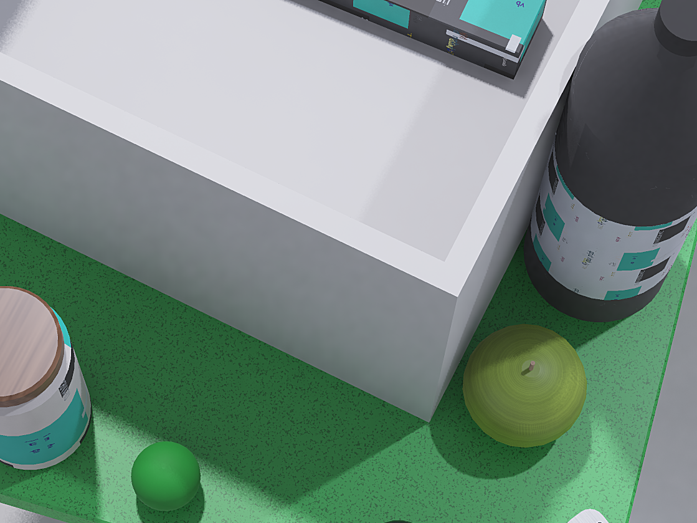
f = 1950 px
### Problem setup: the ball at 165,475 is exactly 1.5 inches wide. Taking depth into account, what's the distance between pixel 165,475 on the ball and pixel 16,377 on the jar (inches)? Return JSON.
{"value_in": 4.8}

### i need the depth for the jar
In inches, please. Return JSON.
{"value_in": 38.9}

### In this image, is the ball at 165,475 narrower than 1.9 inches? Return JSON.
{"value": true}

